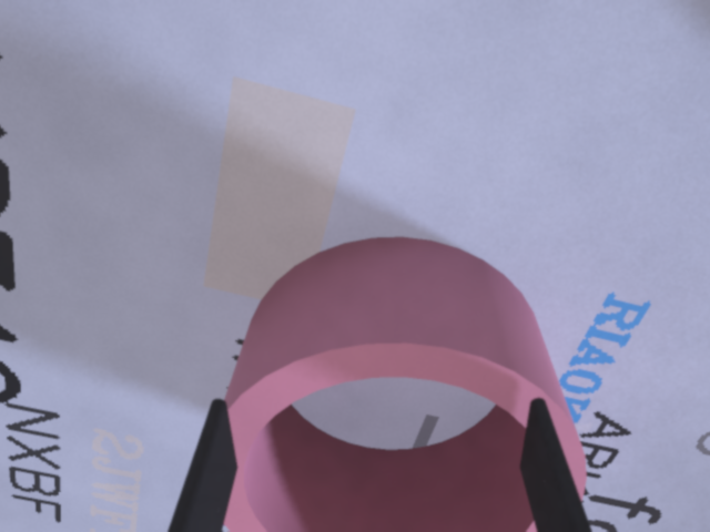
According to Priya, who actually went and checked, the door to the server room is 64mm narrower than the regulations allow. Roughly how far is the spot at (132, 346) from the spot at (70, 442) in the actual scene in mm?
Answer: 55mm.
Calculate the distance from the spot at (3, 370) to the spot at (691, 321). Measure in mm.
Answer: 220mm.
